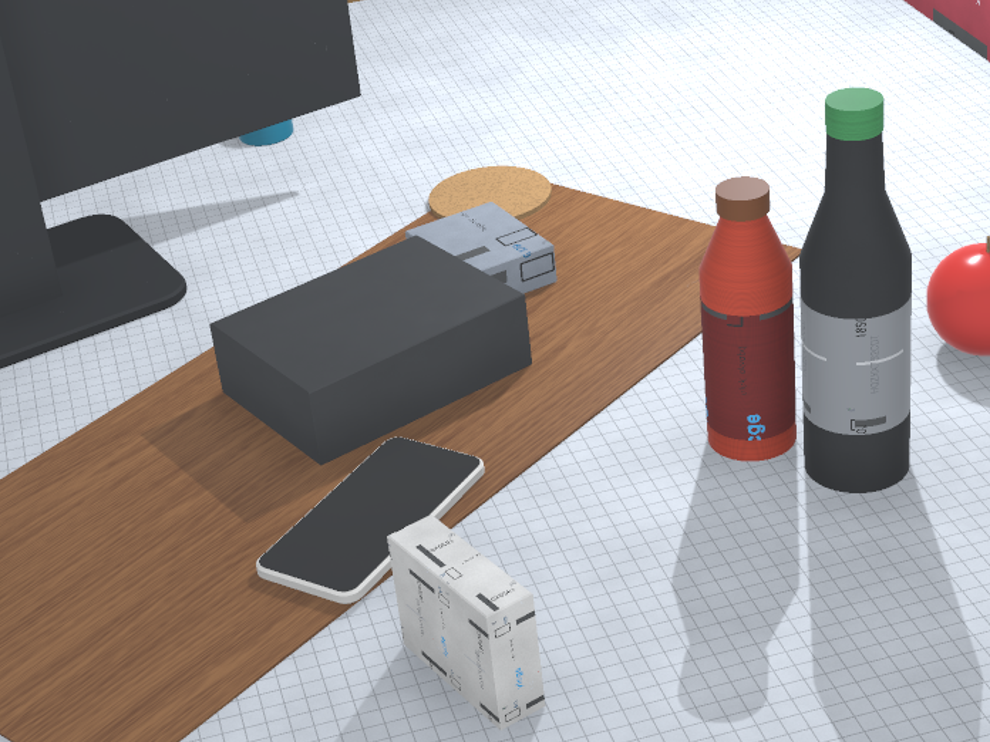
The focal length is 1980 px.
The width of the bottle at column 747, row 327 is 52 mm.
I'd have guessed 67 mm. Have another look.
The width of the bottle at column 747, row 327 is 52 mm.
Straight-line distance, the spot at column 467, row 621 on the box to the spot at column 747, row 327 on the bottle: 263 mm.
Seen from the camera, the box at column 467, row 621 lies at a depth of 974 mm.
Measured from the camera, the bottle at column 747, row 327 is 1118 mm away.
